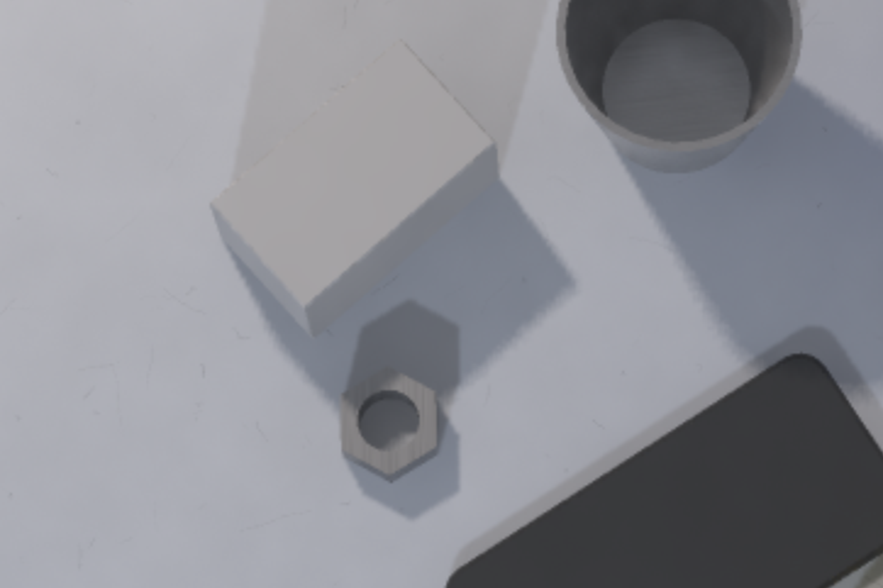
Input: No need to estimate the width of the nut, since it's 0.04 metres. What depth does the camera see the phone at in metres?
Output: 2.53 metres.
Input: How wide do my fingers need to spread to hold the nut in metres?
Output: 0.04 metres.
